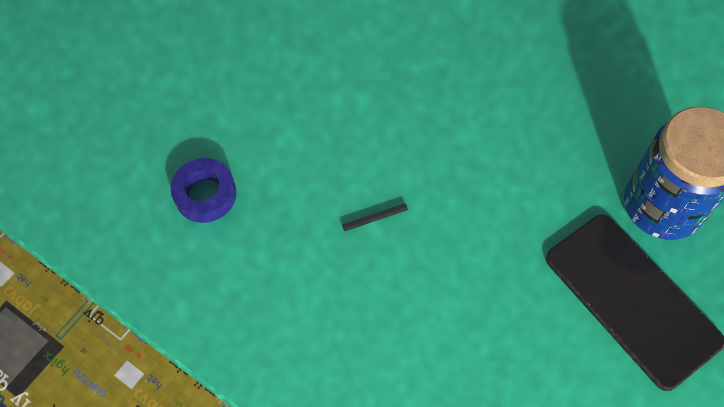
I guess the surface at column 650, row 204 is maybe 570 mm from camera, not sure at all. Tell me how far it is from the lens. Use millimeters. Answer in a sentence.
The depth is 707 mm.
